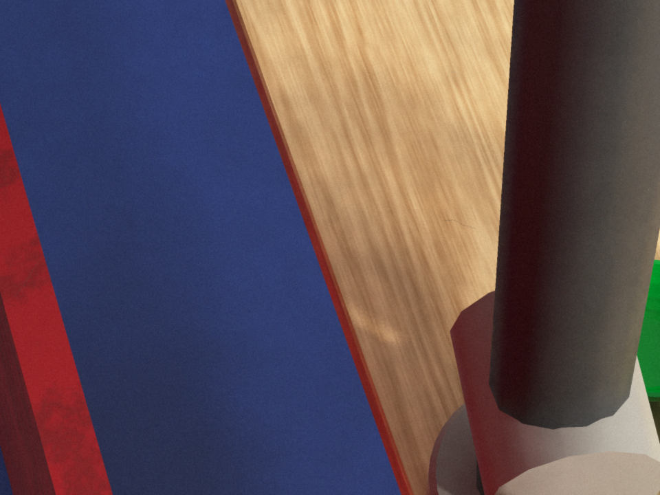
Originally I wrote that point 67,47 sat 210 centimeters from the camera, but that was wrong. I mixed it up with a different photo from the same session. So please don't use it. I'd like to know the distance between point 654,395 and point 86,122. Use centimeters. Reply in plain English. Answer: ~112 centimeters
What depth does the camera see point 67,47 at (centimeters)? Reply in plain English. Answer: The camera is 246 centimeters from point 67,47.
